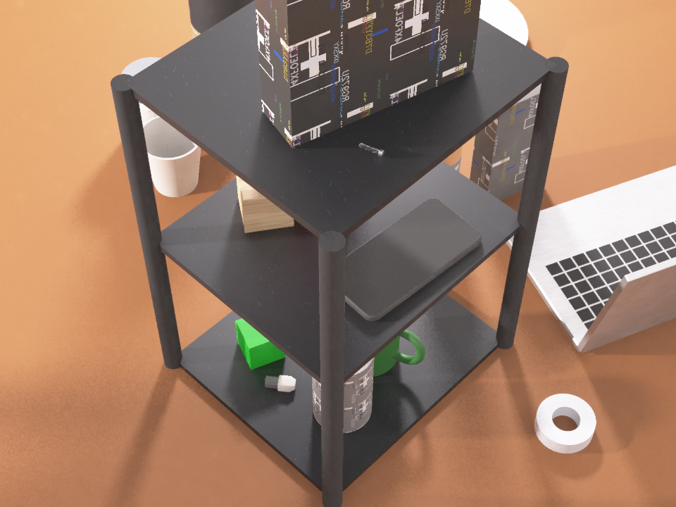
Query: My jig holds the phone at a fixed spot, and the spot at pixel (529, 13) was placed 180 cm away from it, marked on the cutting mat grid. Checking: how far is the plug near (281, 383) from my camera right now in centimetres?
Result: Depth: 136.9 cm.
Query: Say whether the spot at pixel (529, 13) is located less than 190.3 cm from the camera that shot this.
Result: yes
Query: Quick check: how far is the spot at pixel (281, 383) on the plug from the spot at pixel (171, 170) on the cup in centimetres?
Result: 32.2 cm
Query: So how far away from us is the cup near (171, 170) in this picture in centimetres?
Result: That's 151.7 cm.
